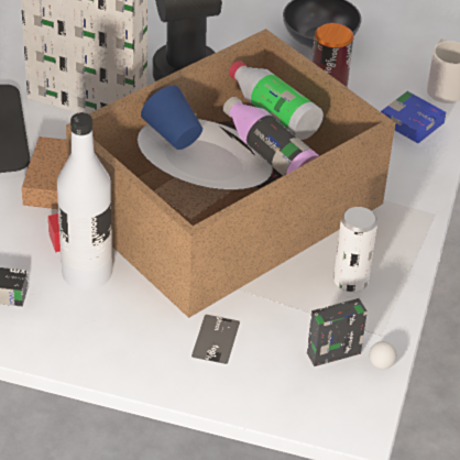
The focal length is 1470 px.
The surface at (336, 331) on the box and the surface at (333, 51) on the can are 59 centimeters apart.
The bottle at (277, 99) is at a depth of 227 centimeters.
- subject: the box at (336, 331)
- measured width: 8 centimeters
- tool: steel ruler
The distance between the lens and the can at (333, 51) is 239 centimeters.
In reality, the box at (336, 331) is 8 centimeters wide.
